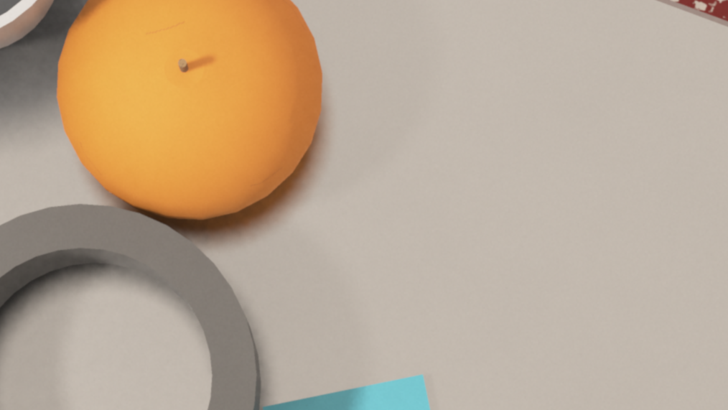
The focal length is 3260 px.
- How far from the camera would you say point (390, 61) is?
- 100.7 cm.
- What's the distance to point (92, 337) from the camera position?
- 99.8 cm.
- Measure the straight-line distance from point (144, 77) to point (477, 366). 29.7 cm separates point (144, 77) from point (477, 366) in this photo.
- 29.7 cm.
